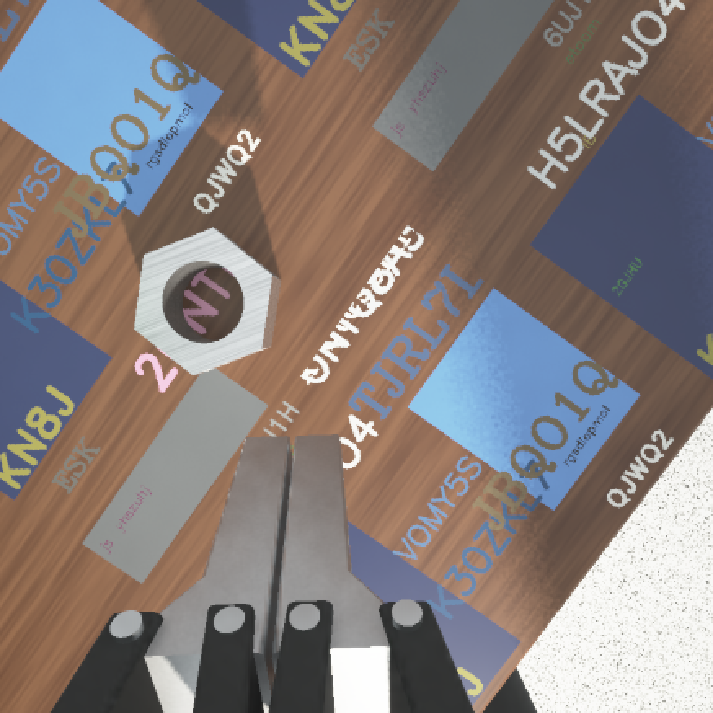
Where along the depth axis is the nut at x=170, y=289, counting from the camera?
Approx. 18.1cm.
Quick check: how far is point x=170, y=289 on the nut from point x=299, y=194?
Approx. 5.2cm.
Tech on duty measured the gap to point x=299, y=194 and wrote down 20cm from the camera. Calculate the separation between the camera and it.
20cm.
